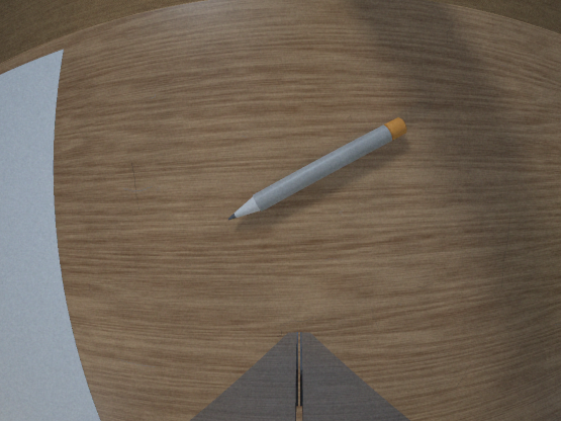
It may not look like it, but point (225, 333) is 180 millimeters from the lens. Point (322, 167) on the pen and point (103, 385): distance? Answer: 221 millimeters
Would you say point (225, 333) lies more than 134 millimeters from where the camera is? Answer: yep
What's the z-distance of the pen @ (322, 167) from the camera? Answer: 162 millimeters
